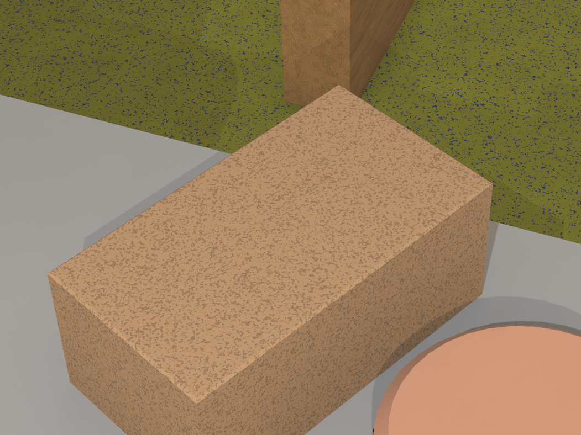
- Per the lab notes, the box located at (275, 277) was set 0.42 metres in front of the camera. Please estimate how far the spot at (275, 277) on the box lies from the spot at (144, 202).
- about 0.11 metres
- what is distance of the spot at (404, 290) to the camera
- about 0.441 metres
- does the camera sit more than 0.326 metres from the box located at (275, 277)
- yes
